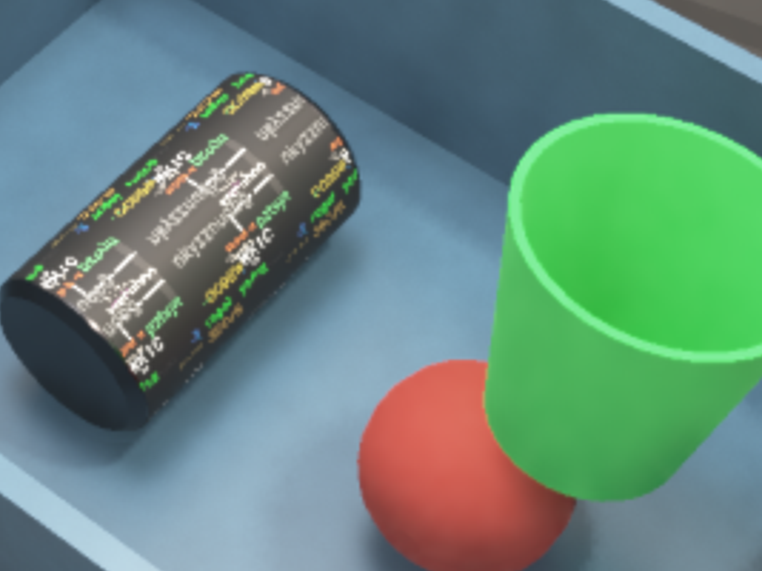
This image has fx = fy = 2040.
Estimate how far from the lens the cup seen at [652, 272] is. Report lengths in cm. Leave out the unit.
62.1
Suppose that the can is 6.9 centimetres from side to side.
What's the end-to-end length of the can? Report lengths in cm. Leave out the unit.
14.4
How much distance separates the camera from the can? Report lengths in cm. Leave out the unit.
72.1
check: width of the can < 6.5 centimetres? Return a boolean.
False
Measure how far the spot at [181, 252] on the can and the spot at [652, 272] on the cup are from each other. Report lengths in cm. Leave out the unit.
16.6
